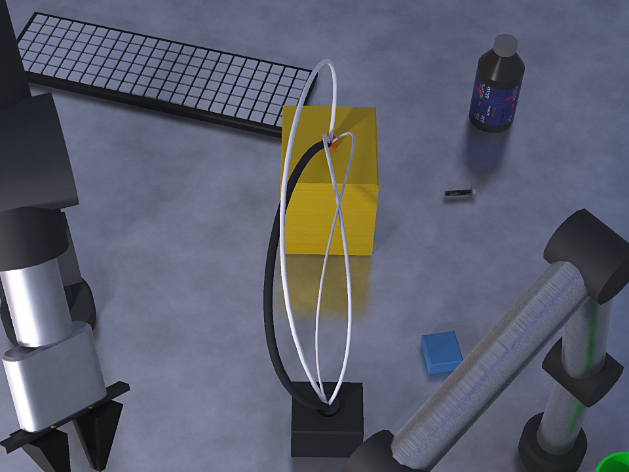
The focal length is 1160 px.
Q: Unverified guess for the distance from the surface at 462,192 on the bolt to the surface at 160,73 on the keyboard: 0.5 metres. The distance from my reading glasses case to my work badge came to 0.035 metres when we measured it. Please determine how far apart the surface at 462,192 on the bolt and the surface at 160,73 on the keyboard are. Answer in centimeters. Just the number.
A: 45.8
